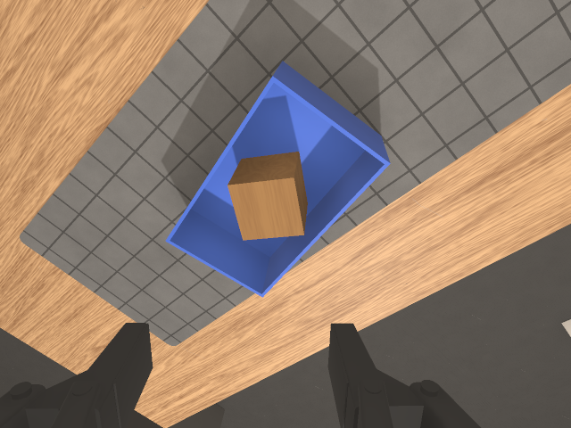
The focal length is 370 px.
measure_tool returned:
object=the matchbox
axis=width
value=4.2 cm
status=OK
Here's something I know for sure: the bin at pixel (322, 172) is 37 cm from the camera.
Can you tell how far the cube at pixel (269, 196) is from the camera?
about 32.3 cm
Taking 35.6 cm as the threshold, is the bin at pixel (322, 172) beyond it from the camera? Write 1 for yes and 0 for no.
1
